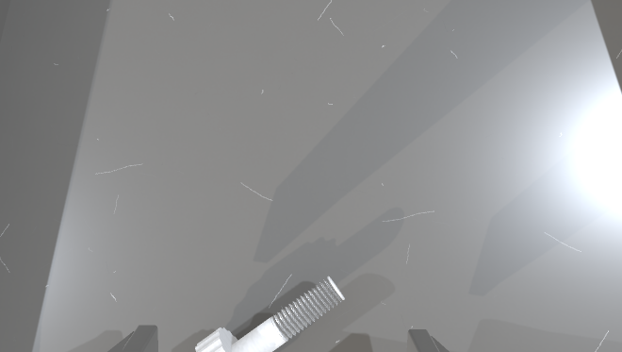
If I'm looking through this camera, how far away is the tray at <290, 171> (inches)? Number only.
5.9
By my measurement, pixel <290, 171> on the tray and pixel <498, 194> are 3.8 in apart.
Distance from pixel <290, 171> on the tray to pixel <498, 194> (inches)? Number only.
3.8
